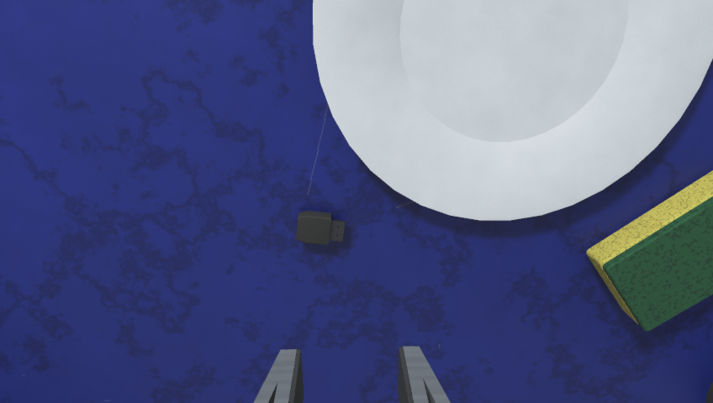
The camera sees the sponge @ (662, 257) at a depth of 27.8 centimeters.
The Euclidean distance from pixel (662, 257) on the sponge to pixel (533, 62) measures 14.9 centimeters.
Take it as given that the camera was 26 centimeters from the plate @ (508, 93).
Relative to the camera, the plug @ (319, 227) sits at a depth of 27.9 centimeters.
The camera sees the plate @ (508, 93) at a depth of 26 centimeters.
